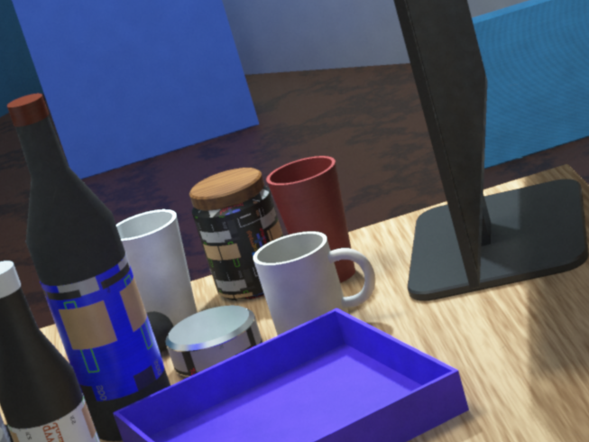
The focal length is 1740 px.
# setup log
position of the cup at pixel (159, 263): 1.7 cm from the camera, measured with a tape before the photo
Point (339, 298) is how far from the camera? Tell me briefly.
I'd say 1.59 metres.
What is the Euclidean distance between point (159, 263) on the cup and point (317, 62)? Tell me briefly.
That's roughly 3.61 metres.
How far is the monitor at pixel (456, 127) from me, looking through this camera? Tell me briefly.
1.48 metres, roughly.
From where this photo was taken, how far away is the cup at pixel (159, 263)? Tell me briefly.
That 1.7 cm doesn't fit this picture. I'd estimate 1.67 metres.
